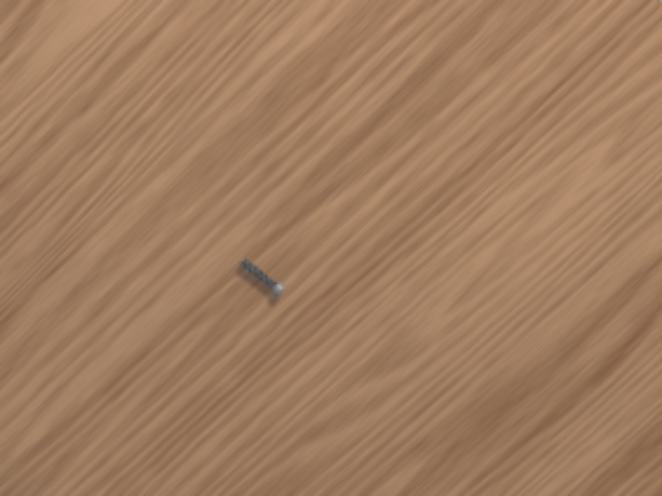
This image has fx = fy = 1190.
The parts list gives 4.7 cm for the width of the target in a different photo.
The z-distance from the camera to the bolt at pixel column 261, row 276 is 38.8 cm.
